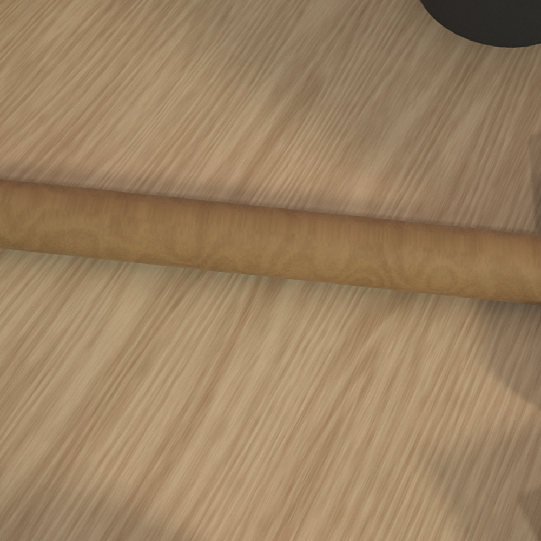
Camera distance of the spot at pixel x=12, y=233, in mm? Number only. 270
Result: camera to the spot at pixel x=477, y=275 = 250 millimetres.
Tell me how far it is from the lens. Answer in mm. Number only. 250
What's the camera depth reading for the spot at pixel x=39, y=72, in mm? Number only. 314
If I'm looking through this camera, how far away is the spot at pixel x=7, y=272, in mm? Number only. 267
